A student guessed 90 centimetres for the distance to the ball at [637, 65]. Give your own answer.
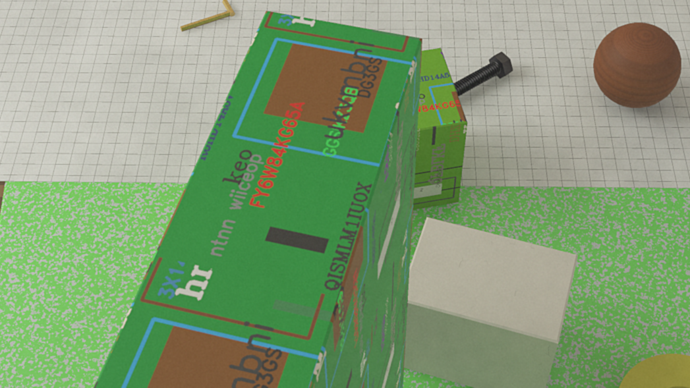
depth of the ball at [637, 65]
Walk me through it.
Real size: about 5.5 cm
Opposite edges: (593, 65), (681, 65)
Size in pixels = 681 - 593 = 88 px
Focal length: about 1050 px
Depth = focal length * real size / size in pixels = 1050 * 5.5 / 88 = 65.6 cm
